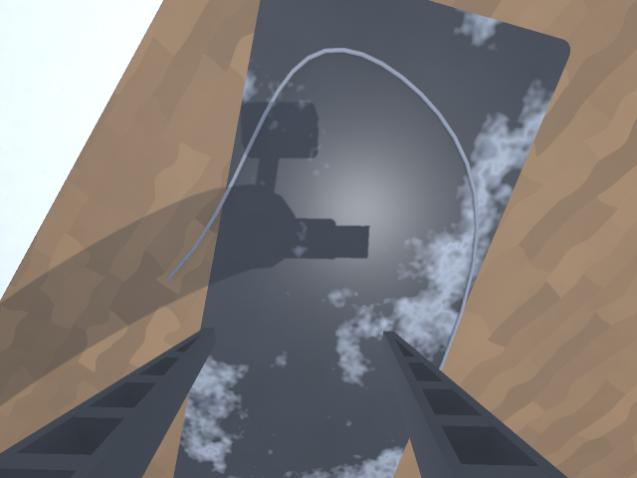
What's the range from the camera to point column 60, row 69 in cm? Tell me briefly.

About 84.3 centimeters from the camera.

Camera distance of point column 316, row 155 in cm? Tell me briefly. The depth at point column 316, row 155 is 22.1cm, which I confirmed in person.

22.1 centimeters from the camera.

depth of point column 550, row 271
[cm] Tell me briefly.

Depth: 23.7 centimeters.

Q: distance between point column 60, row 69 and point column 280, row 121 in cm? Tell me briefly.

109 centimeters

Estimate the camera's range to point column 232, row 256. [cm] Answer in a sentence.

The camera is 24.2 centimeters from point column 232, row 256.

